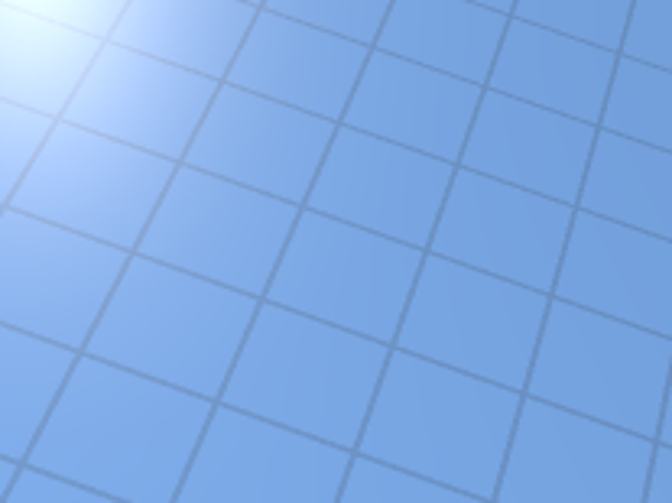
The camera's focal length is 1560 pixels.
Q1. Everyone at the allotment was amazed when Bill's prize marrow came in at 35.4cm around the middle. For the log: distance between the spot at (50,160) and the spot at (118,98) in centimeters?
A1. Approximately 2cm

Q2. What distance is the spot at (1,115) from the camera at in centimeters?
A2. Approximately 27.6cm

